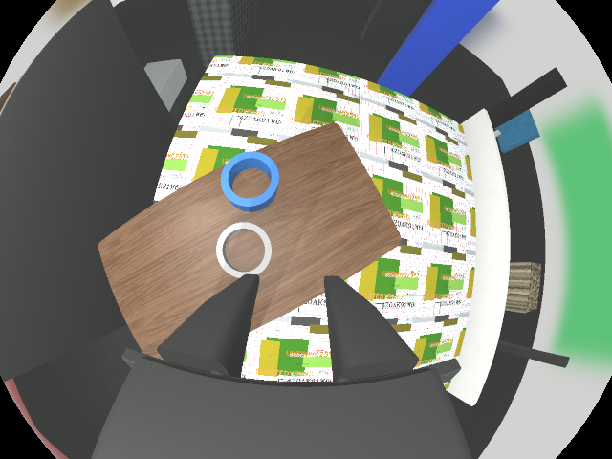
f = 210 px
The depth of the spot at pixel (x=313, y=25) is 154.6 centimeters.
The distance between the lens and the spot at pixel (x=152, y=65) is 97 centimeters.
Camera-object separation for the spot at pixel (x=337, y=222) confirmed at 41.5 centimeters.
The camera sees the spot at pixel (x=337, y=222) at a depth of 41.5 centimeters.
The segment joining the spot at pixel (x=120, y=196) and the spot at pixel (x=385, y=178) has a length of 82 centimeters.
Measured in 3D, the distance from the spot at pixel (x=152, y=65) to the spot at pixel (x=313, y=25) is 170.1 centimeters.
